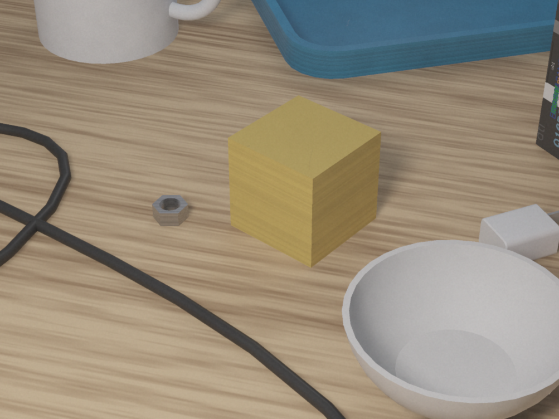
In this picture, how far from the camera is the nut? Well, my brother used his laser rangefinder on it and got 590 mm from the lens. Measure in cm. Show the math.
Depth ≈ 59.0 cm (your figure)
So the depth is 59.0 cm.
